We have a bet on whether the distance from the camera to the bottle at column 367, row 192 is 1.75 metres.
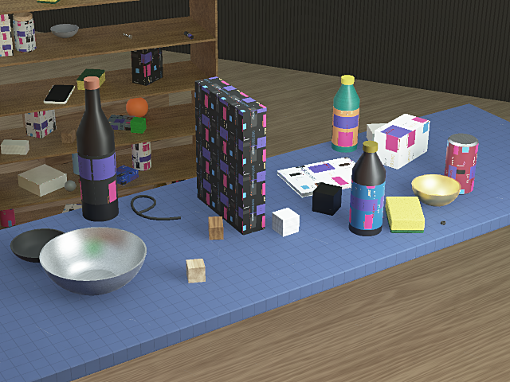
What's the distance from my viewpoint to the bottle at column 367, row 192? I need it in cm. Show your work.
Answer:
Real size ≈ 6.6 cm
Endpoints: (350, 187), (384, 189)
Size in the image = √((384 − 350)² + (189 − 187)²) = 34 px
Focal length ≈ 1020 px
Distance = focal length × real size / size in the image = 1020 × 6.6 / 34 = 198.0 cm
